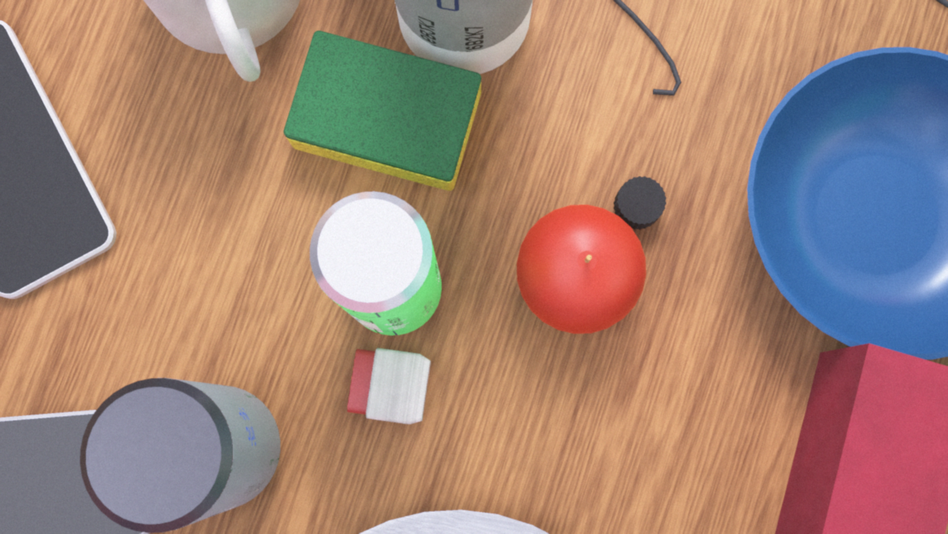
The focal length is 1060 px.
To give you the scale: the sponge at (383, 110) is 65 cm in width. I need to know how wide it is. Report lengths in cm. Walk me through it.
65 cm can't be right, so I'll go by the picture.
Distance ≈ 57.7 cm
Opposite edges: (366, 168), (398, 51)
Span in the image = sqrt((398 - 366)^2 + (168 - 51)^2) = 121 px
Actual span = distance * span in the image / focal length = 57.7 * 121 / 1060 = 6.6 cm
